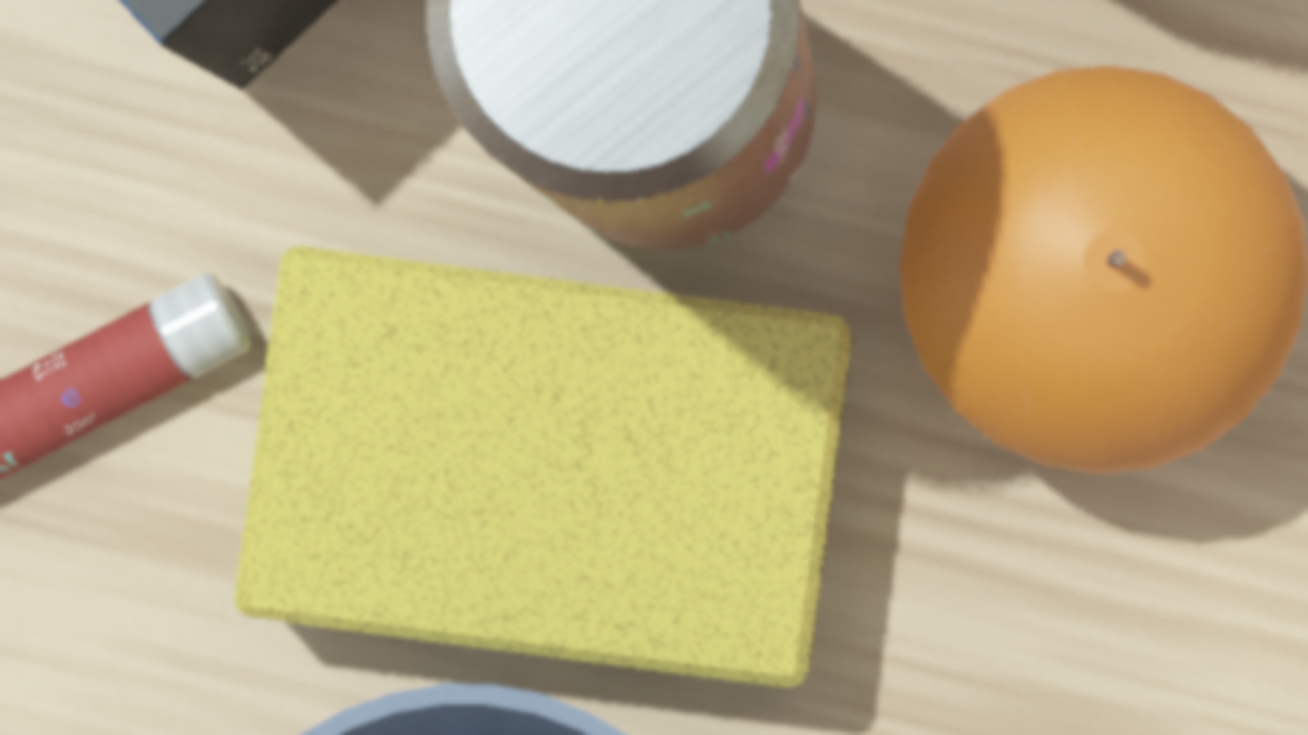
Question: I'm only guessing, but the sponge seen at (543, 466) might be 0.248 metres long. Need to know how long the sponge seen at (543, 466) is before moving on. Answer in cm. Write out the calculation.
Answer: Distance from the camera ≈ 62.2 cm
Opposite edges: (259, 429), (830, 503)
Apparent span = √((830 − 259)² + (503 − 429)²) = 576 px
Focal length ≈ 3700 px
Actual span = distance from the camera × apparent span / focal length = 62.2 × 576 / 3700 = 9.7 cm
